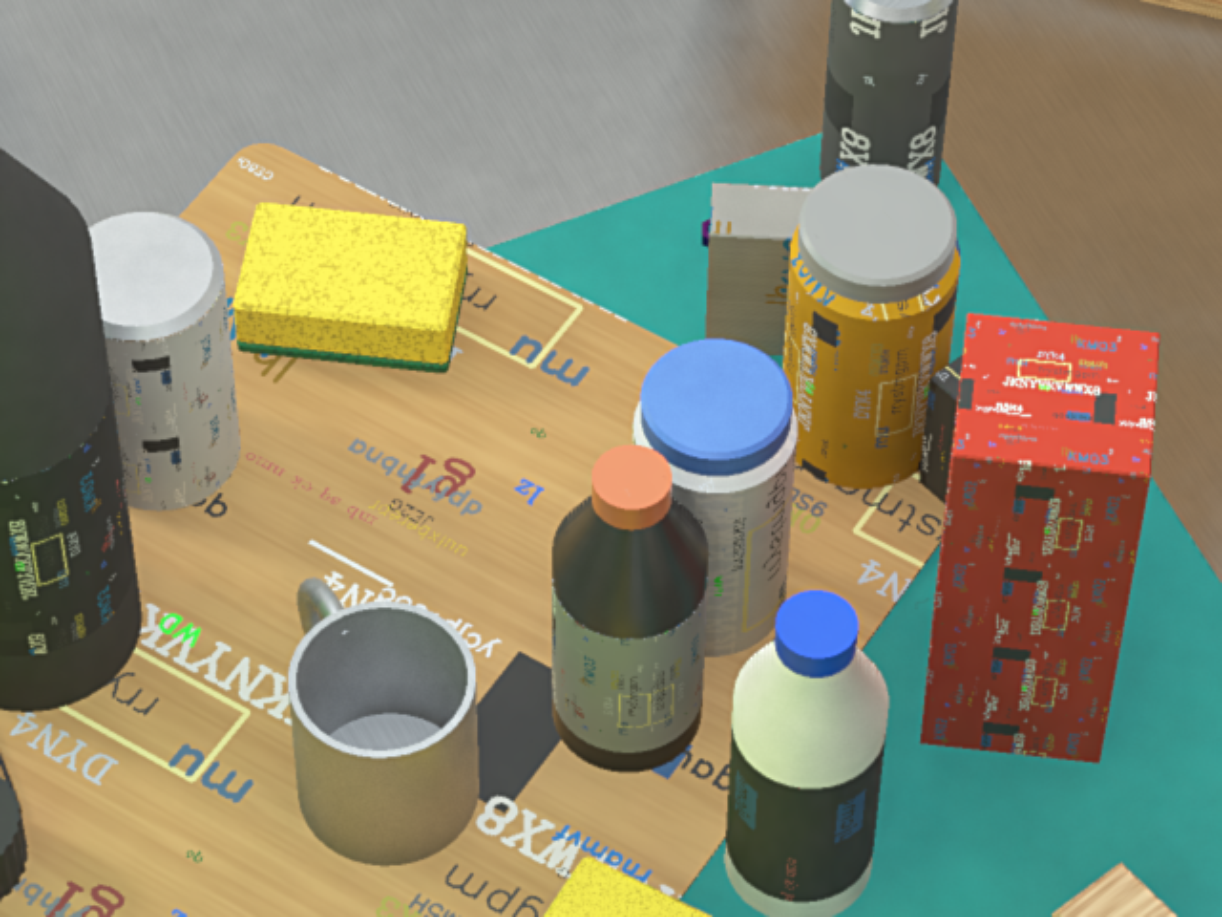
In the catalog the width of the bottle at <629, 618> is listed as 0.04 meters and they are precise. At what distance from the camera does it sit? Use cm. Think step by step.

True span = 4.0 cm (as stated)
Opposite edges: (552, 609), (705, 609)
Apparent span = 705 − 552 = 153 px
Focal length ≈ 4400 px
Distance = focal length × true span ÷ apparent span = 4400 × 4.0 ÷ 153 = 115.0 cm
